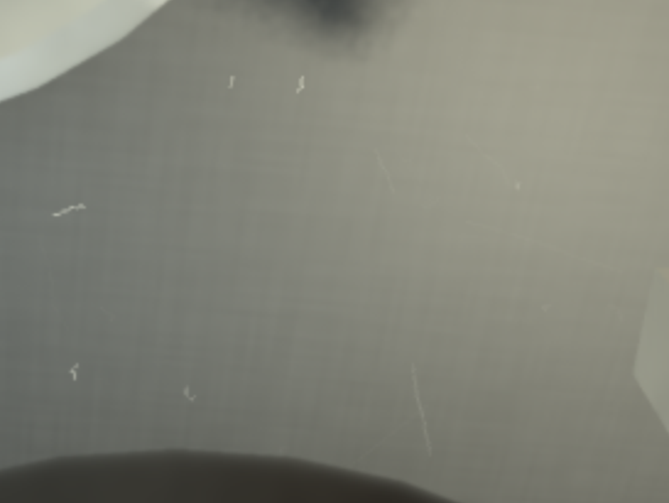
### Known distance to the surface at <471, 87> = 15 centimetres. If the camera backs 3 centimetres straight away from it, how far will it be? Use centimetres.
18 centimetres

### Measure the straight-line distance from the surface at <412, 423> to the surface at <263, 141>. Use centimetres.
about 5.5 centimetres

